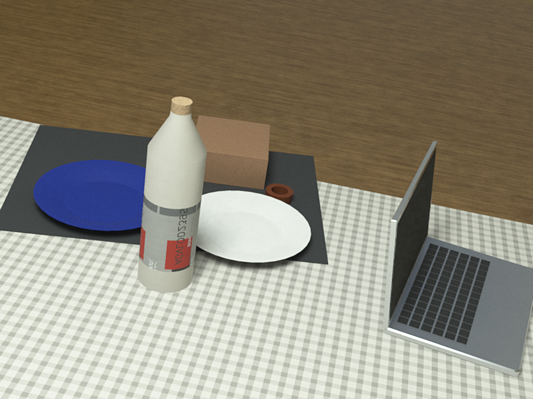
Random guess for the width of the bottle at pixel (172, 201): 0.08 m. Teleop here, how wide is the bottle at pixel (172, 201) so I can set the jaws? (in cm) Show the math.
Depth ≈ 134.3 cm
Edge pixels: (144, 192), (201, 197)
Apparent size = √((201 - 144)² + (197 - 192)²) = 57 px
Focal length ≈ 890 px
True size = depth · apparent size / focal length = 134.3 · 57 / 890 = 8.6 cm
